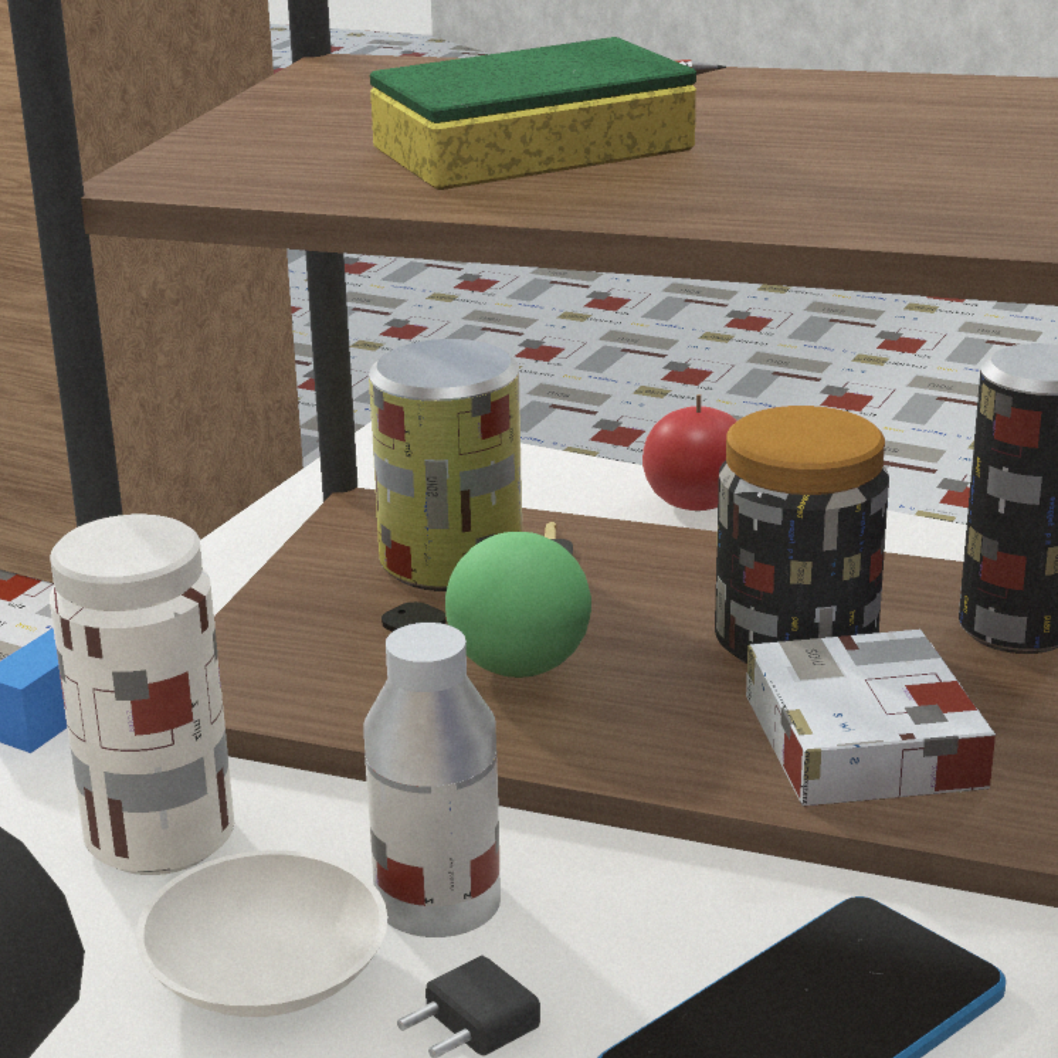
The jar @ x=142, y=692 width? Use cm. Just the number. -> 6.2
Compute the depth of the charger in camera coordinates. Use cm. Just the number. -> 71.1
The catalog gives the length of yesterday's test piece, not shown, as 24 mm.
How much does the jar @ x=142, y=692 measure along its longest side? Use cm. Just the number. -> 14.8
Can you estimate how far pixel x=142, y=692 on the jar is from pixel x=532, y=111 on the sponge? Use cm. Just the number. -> 27.4
